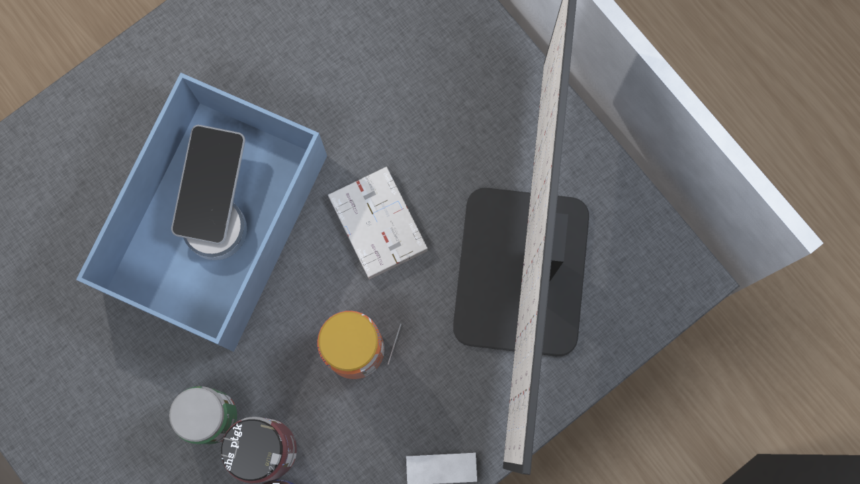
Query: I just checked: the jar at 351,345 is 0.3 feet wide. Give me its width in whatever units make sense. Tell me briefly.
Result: 0.3 feet wide.
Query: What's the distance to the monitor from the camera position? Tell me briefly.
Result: That's 5.3 feet.
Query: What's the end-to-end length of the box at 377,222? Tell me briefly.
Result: 0.4 feet.
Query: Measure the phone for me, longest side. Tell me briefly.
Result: It's 0.5 feet long.
